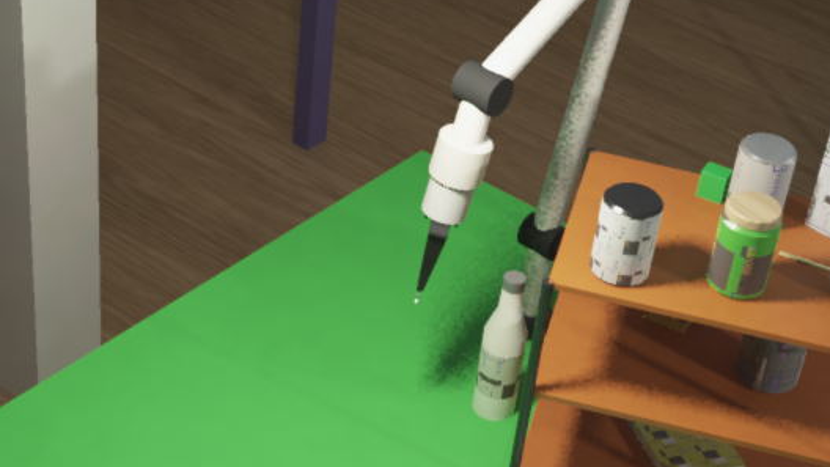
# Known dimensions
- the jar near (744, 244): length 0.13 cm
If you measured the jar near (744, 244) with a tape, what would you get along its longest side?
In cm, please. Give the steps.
0.13 cm can't be right, so I'll go by the picture.
Distance ≈ 206.3 cm
Opposite edges: (731, 298), (758, 192)
Span in pixels = sqrt((758 - 731)^2 + (298 - 192)^2) = 109 px
Focal length ≈ 1700 px
Real span = distance * span in pixels / focal length = 206.3 * 109 / 1700 = 13.2 cm
